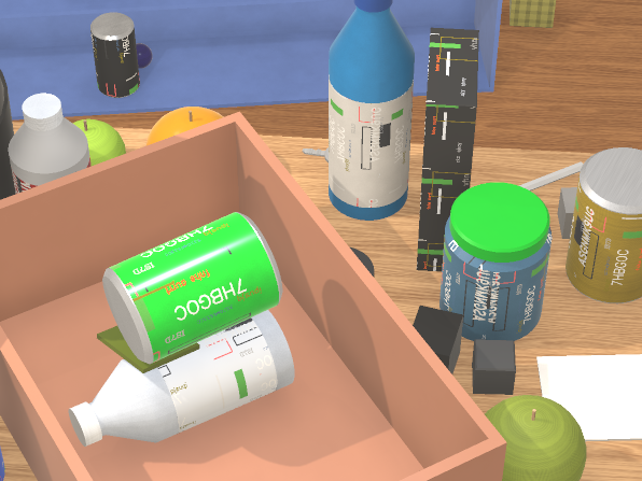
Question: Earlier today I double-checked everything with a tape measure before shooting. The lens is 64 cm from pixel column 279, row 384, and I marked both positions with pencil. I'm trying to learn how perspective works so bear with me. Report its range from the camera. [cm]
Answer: 64

